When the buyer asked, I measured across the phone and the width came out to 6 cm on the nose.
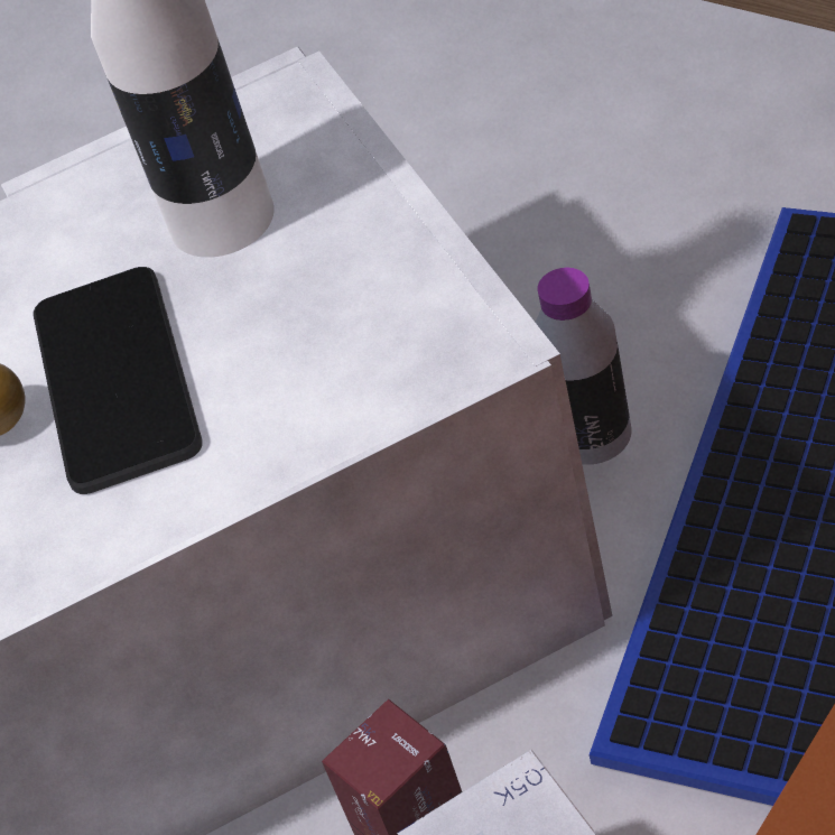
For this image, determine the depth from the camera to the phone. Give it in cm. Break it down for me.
Actual size = 6.0 cm (given)
Edge pixels: (51, 397), (179, 361)
Size in the image = sqrt((179 - 51)**2 + (397 - 361)**2) = 133 px
Focal length ~ 1900 px
Depth = focal length * actual size / size in the image = 1900 * 6.0 / 133 = 85.7 cm
